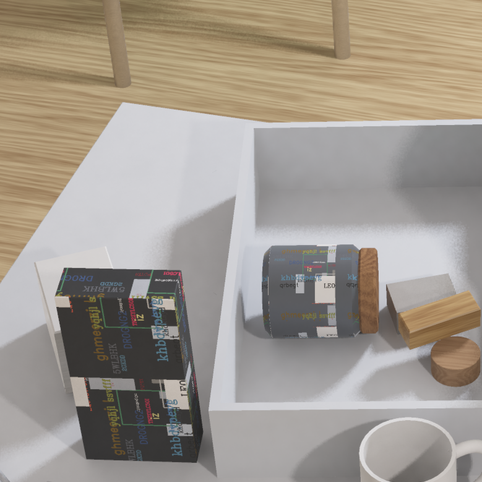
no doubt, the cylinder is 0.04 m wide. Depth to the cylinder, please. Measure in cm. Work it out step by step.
True size = 4.0 cm (from the question)
Endpoints: (430, 361), (480, 361)
Size in the image = 480 - 430 = 50 px
Focal length ≈ 1810 px
Distance from the camera = focal length · true size / size in the image = 1810 · 4.0 / 50 = 144.8 cm
